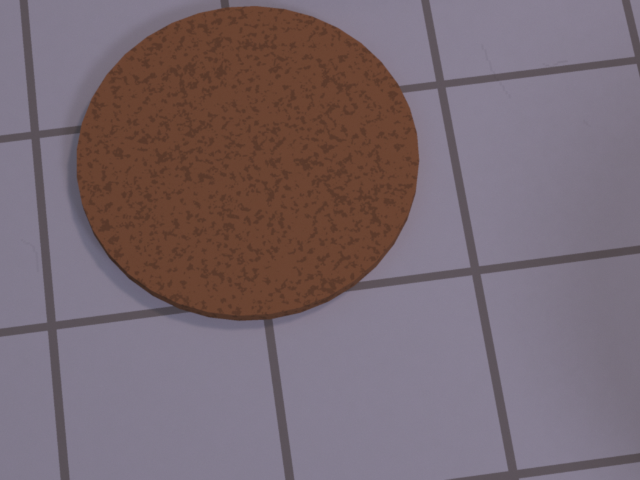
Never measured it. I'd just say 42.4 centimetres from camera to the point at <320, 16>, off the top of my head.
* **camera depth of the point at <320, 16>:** 52.9 centimetres
